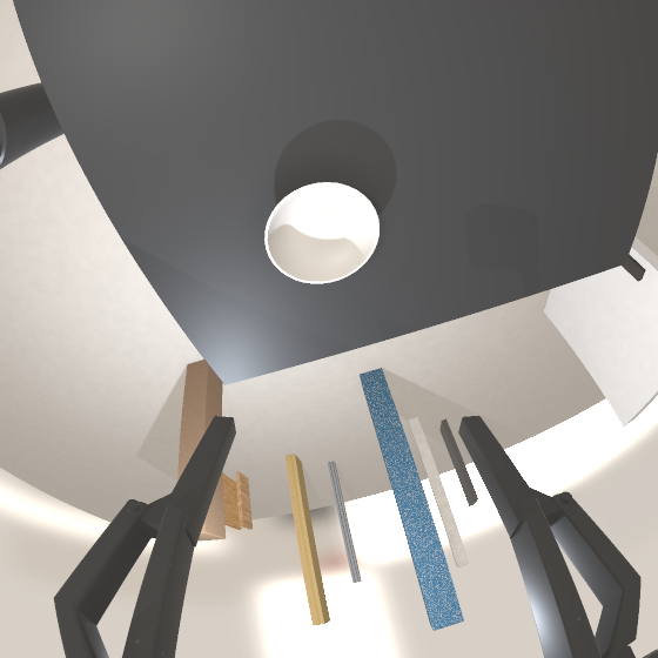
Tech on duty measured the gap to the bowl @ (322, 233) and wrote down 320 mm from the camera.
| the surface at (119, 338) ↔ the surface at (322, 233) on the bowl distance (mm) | 1413 |
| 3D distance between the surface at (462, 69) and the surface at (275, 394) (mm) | 1772 |
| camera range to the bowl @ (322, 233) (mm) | 320 |
